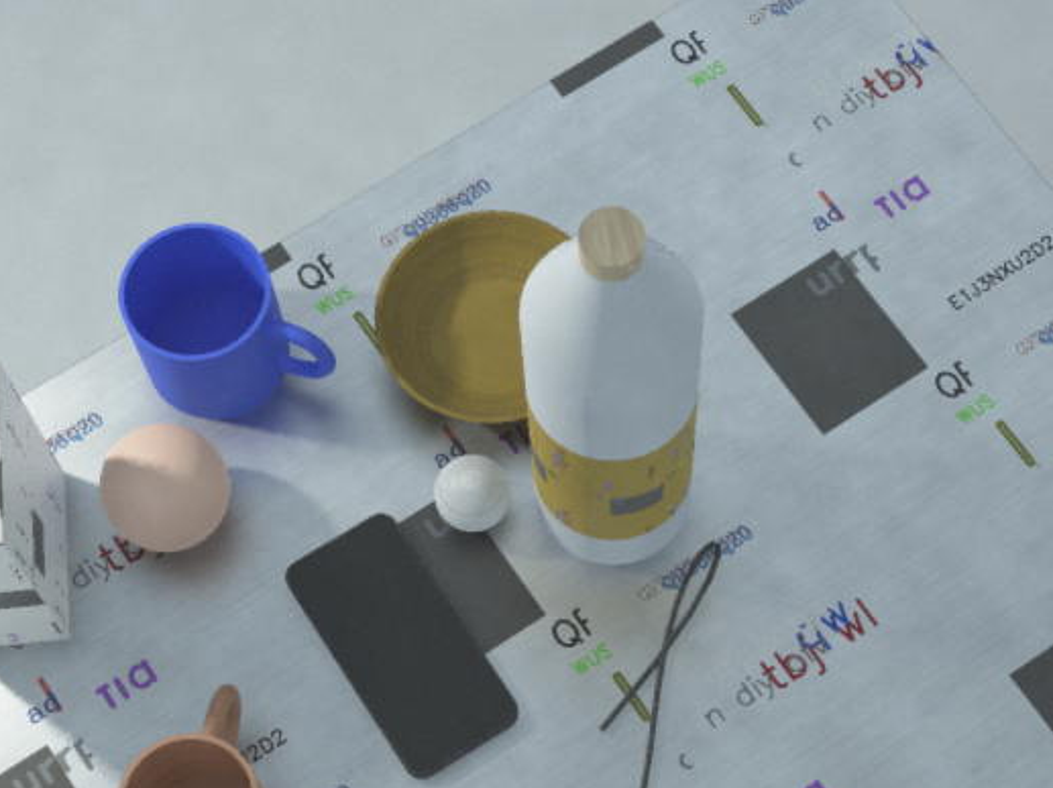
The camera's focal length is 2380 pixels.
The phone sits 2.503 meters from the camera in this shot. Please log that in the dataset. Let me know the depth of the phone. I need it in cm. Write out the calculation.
Depth = 250.3 cm (as stated)
Answer: 250.3 cm
